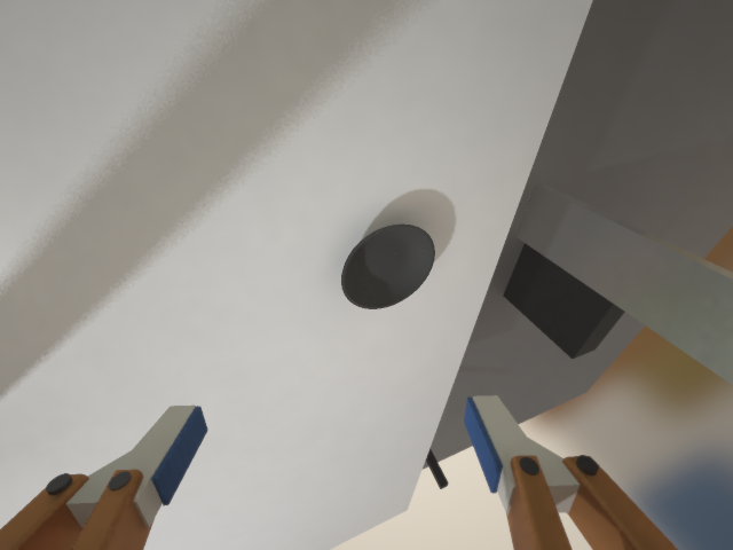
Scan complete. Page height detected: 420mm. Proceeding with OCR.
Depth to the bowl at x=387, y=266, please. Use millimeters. 336mm.
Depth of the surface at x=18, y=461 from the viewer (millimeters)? 308mm.
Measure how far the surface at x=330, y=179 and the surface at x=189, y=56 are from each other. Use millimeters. 117mm.
